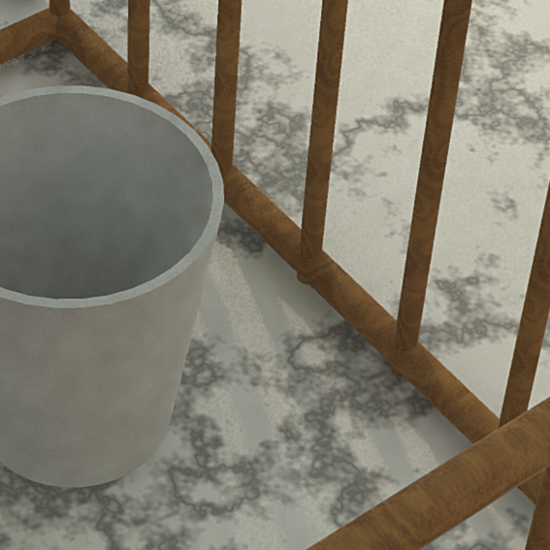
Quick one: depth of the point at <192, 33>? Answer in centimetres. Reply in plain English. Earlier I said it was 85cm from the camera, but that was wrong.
The range from the camera to the point at <192, 33> is 77.5cm.
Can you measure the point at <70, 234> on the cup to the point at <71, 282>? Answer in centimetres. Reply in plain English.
The segment joining the point at <70, 234> on the cup and the point at <71, 282> has a length of 1.9cm.
